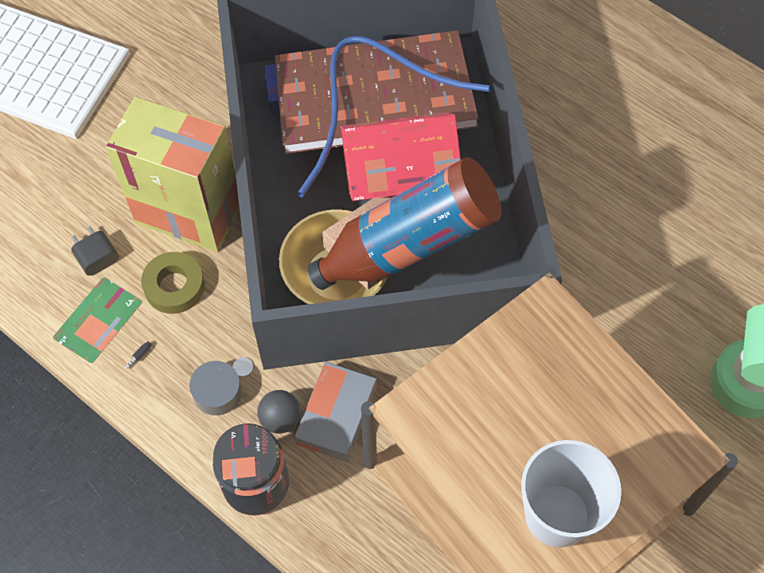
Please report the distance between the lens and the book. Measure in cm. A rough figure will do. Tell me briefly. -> 129 centimeters from the camera.
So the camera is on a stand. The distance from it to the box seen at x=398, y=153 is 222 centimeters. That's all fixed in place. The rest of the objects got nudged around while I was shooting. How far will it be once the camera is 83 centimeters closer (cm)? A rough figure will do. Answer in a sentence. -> That would be 139 centimeters.
